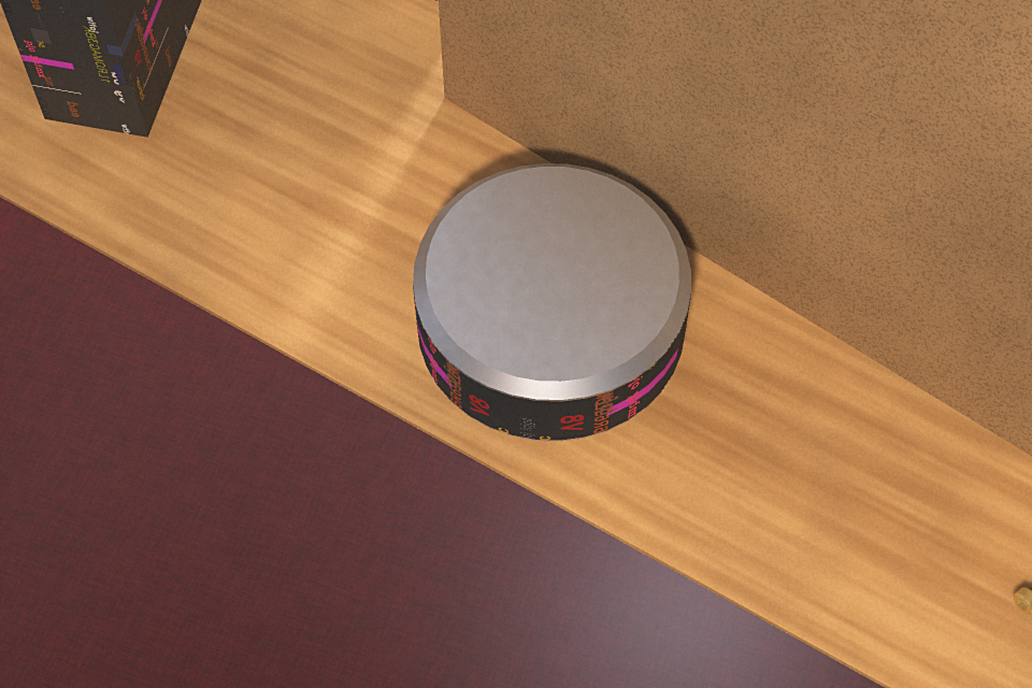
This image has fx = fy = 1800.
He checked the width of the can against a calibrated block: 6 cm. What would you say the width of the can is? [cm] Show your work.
True size = 6.0 cm (your figure)
Answer: 6.0 cm
